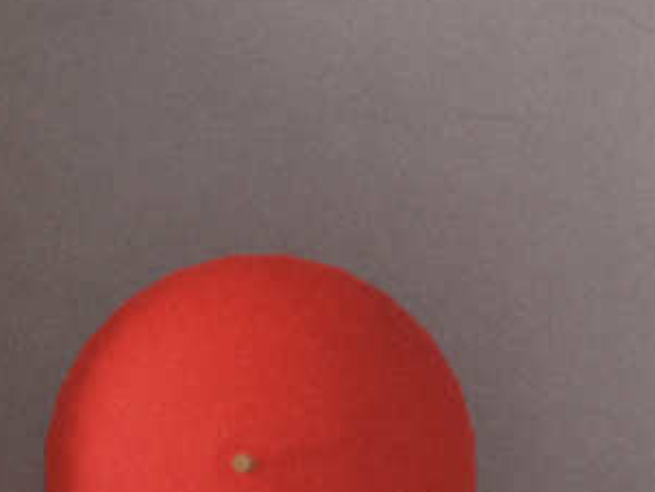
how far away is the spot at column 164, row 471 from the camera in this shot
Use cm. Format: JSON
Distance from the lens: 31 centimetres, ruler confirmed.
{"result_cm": 31}
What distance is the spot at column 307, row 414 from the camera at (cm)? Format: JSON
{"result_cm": 31}
